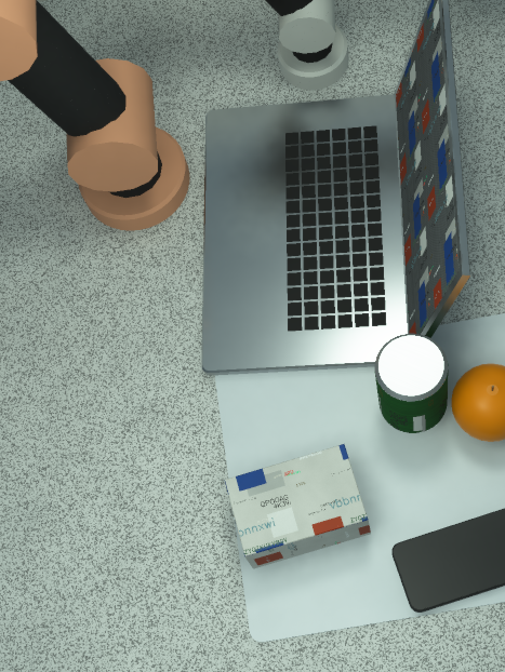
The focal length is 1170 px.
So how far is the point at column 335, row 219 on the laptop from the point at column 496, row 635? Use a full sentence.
Measured point to point, the point at column 335, row 219 on the laptop and the point at column 496, row 635 are 50.4 centimetres apart.
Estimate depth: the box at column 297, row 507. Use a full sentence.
The box at column 297, row 507 sits 119.8 centimetres from the camera.
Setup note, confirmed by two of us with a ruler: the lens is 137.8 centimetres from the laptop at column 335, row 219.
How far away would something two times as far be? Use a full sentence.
It works out to 275.6 centimetres.
